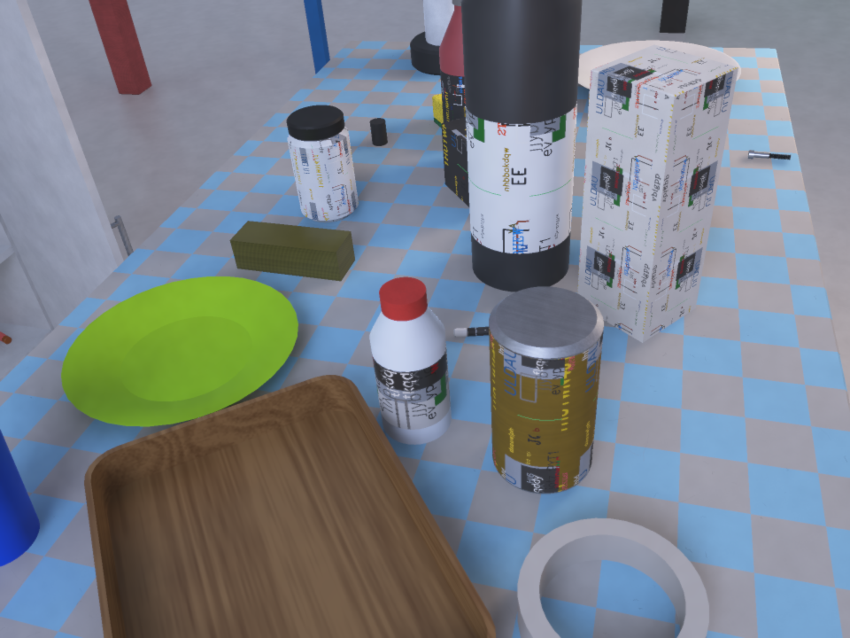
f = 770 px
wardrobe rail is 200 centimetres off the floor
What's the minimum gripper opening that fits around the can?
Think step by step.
Distance from the camera ≈ 45.6 cm
Endpoints: (490, 389), (598, 389)
Apparent size = 598 − 490 = 108 px
True size = distance from the camera × apparent size ÷ focal length = 45.6 × 108 ÷ 770 = 6.4 cm
